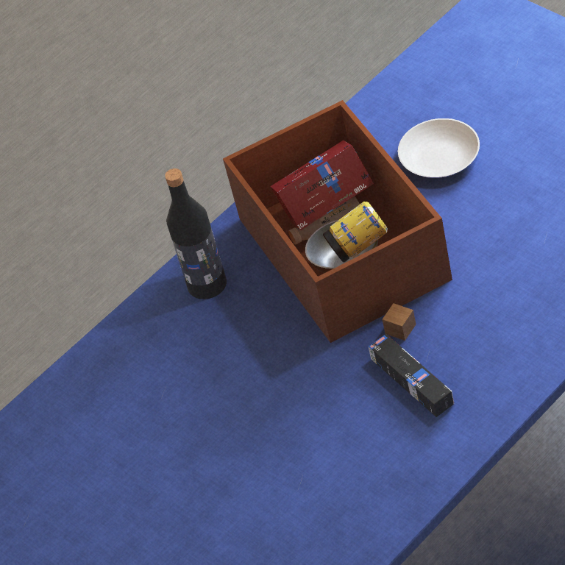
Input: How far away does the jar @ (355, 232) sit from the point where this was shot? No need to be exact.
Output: It's about 3.6 metres away.
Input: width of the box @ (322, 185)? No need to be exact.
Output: Somewhere near 0.1 metres.
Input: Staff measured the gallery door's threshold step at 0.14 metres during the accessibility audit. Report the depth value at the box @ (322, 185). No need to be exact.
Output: Its depth is about 3.7 metres.
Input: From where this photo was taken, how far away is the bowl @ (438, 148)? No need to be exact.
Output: About 3.9 metres.
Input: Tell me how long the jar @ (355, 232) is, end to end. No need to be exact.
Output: 0.1 metres.
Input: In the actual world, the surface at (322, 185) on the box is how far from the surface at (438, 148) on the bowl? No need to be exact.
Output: ~0.3 metres
